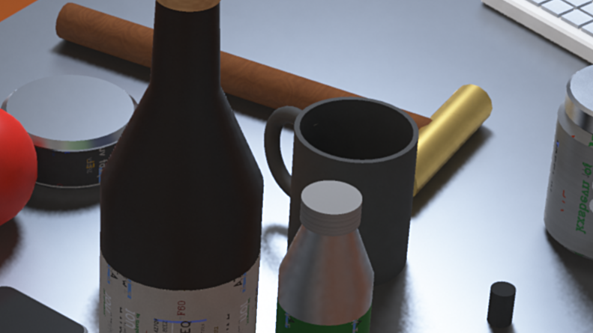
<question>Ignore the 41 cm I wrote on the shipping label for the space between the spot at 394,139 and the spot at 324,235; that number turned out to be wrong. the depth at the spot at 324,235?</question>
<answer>113.2 cm</answer>
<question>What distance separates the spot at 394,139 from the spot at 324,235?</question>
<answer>22.1 cm</answer>
